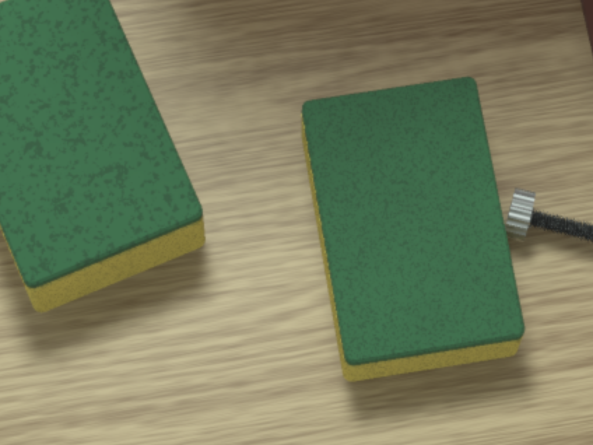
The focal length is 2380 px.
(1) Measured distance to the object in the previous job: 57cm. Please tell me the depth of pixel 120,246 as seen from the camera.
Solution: 85.4cm
